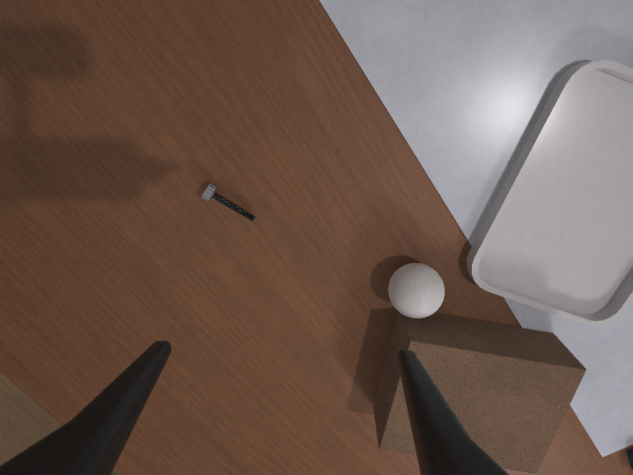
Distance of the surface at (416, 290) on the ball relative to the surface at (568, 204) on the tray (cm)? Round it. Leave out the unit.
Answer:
18
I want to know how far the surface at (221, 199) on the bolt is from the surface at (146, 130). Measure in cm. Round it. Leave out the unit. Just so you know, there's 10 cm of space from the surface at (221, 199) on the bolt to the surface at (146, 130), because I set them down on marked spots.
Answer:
10
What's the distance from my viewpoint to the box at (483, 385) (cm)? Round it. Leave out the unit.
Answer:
42
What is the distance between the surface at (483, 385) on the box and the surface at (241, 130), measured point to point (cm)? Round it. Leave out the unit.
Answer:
35
